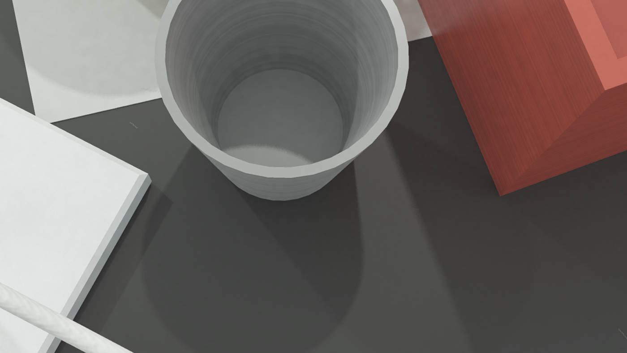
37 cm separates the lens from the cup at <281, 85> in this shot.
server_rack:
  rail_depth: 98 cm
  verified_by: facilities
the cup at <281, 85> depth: 37 cm
